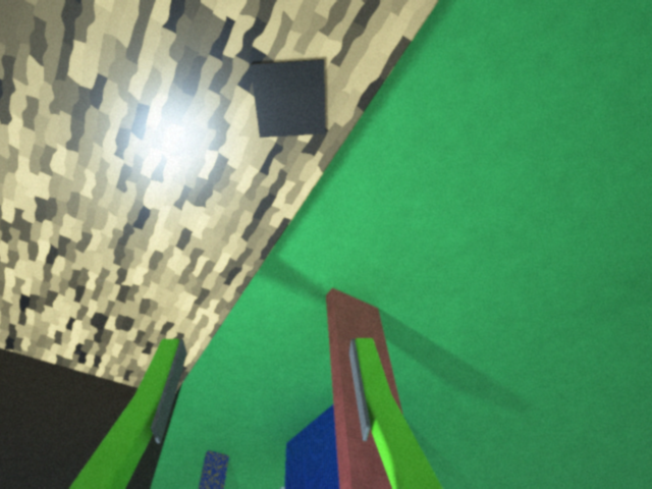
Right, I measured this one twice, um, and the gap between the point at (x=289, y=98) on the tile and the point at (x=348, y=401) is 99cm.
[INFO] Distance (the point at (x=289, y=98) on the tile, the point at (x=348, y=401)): 99cm.
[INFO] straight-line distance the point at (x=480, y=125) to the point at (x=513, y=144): 14cm.
